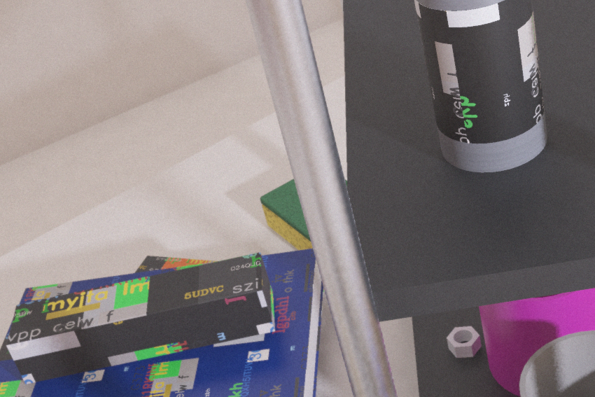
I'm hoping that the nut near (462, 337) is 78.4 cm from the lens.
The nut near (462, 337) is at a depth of 74.4 cm.
